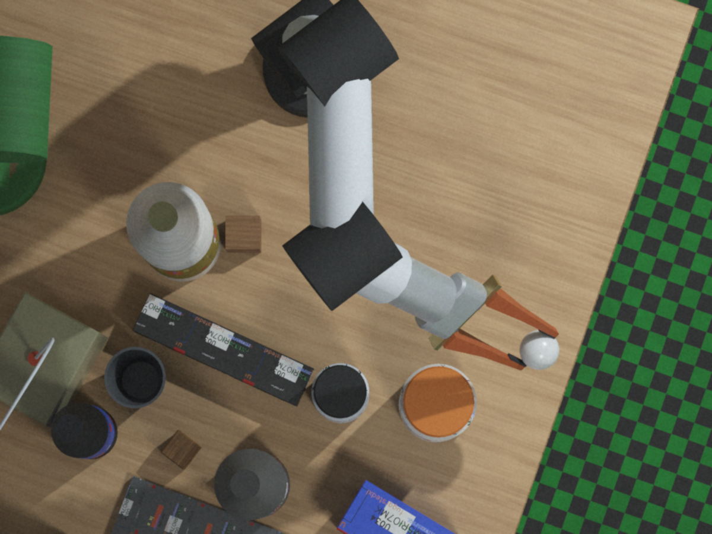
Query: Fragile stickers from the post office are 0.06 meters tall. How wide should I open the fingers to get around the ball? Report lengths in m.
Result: 0.04 meters.
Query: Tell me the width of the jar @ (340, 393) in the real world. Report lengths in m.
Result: 0.06 meters.
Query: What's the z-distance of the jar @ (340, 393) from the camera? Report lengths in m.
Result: 2.95 meters.
